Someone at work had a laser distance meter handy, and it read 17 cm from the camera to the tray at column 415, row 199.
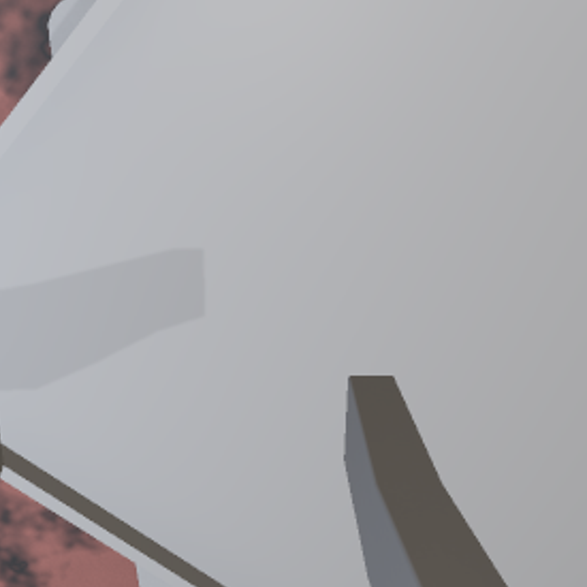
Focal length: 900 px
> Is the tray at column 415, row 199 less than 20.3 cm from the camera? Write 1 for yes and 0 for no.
1
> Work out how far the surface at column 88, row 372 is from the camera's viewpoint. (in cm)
Around 18.4 cm.
